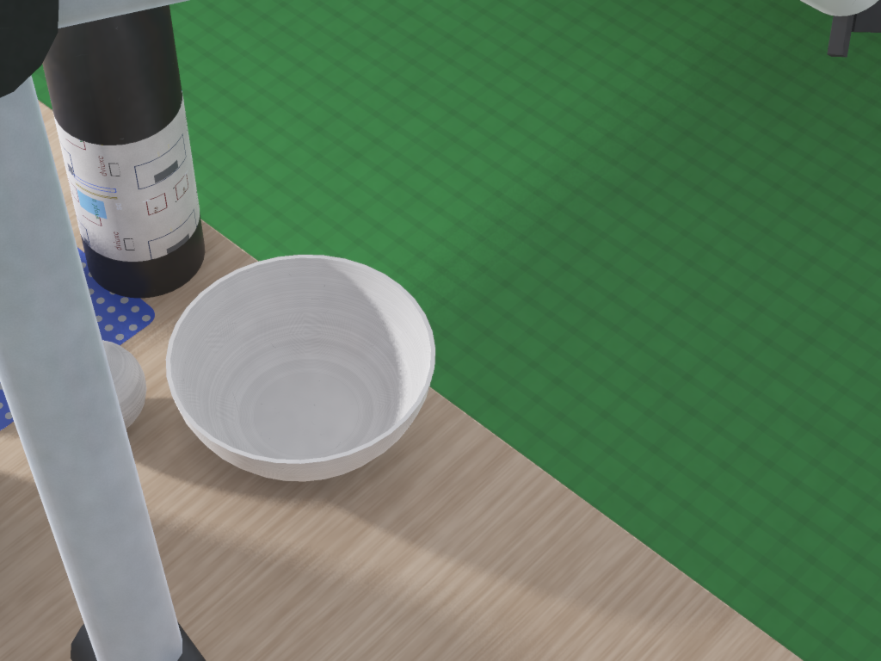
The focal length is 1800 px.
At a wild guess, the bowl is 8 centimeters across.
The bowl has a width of 18 centimeters.
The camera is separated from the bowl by 127 centimeters.
